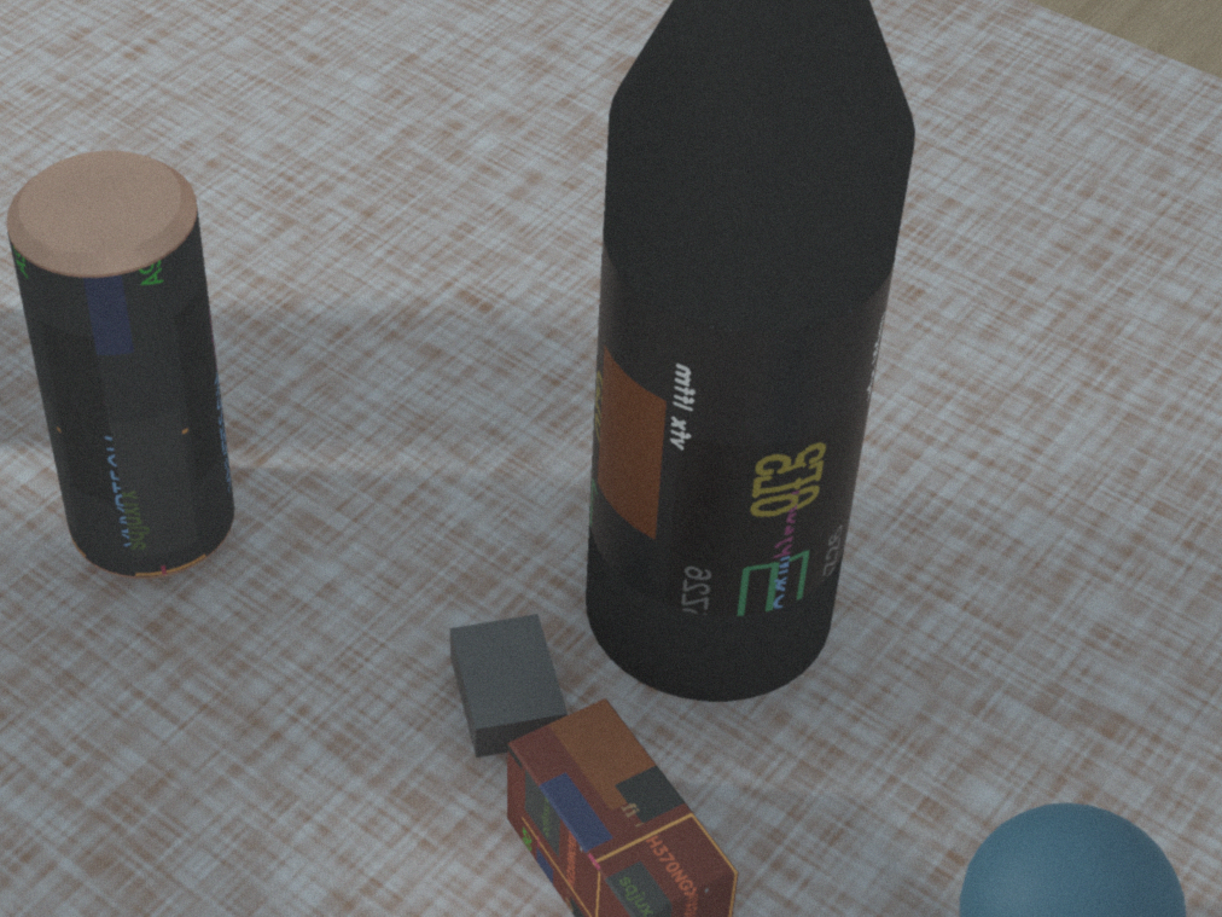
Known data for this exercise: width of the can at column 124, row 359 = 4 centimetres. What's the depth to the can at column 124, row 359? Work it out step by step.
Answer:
Real size ≈ 4.0 cm (as stated)
Endpoints: (36, 375), (215, 353)
Size in the image = √((215 - 36)² + (375 - 353)²) = 180 px
Focal length ≈ 2190 px
Depth = focal length × real size / size in the image = 2190 × 4.0 / 180 = 48.7 cm
